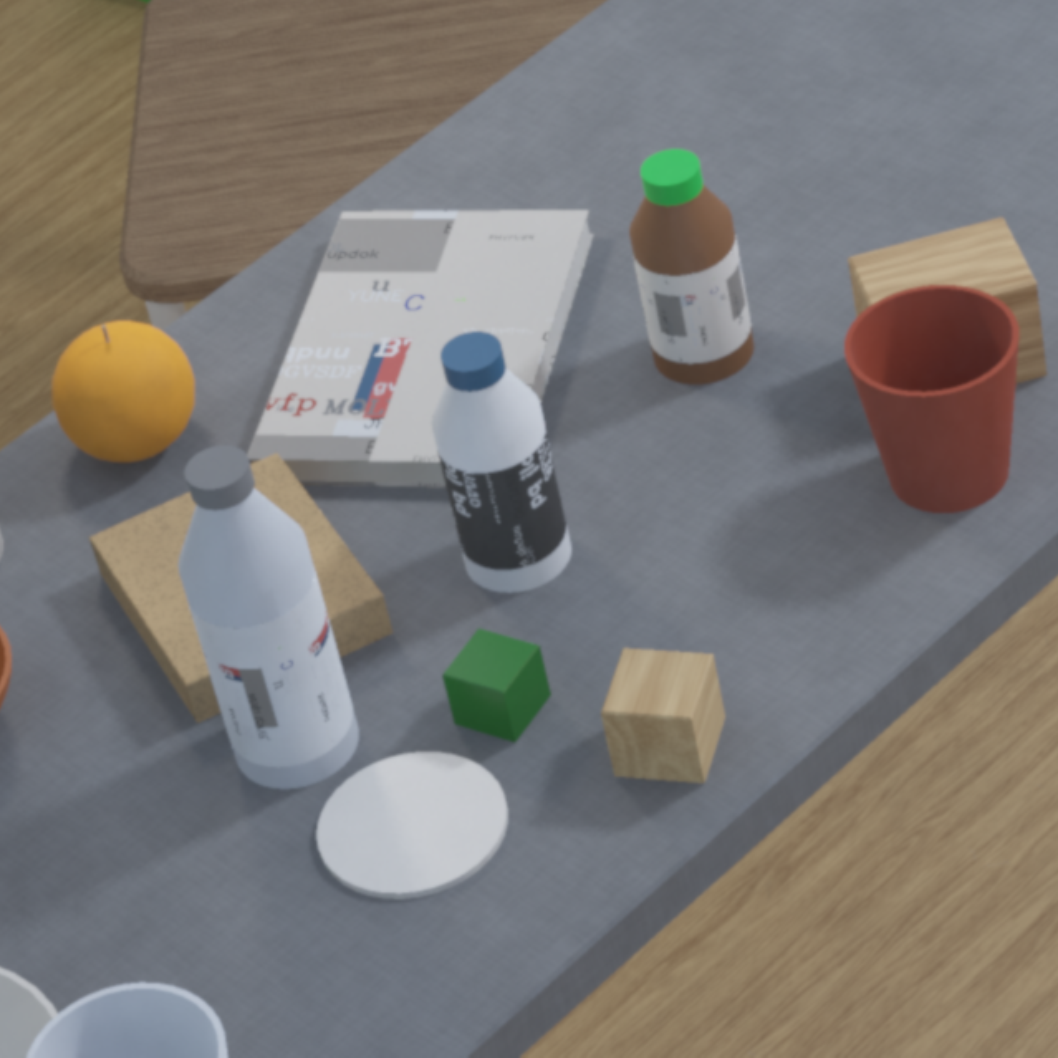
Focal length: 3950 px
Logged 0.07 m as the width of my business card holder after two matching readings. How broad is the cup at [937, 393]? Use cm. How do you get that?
Distance from the camera: about 189.6 cm
Endpoints: (861, 399), (1014, 399)
Apparent span = 1014 - 861 = 153 px
Physical span = distance from the camera * apparent span / focal length = 189.6 * 153 / 3950 = 7.3 cm
